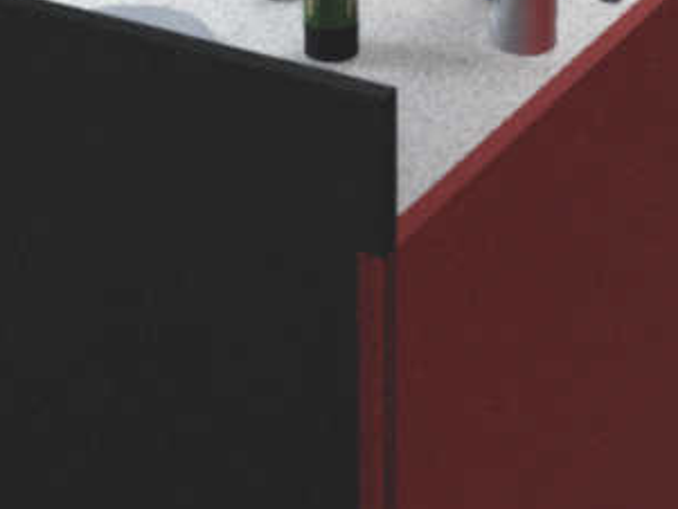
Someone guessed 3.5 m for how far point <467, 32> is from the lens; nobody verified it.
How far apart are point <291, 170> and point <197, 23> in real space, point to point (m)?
Roughly 1 m in a straight line.
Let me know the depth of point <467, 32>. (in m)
I'd estimate 2.6 m.
